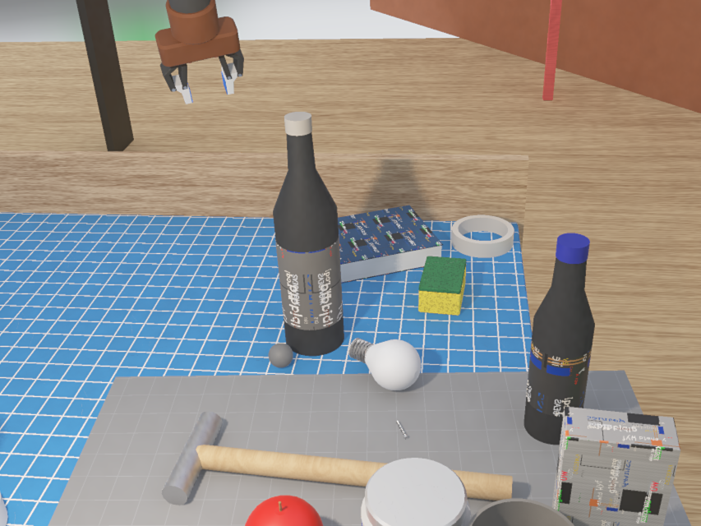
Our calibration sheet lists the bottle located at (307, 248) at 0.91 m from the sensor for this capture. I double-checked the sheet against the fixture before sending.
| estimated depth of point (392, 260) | 1.144 m |
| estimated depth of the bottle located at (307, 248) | 0.91 m |
